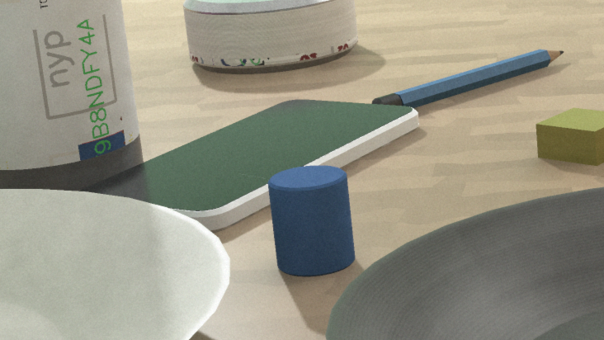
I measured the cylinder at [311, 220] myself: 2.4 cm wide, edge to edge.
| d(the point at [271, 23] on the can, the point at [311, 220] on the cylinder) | 28.7 cm. |
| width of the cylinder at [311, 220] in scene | 2.4 cm. |
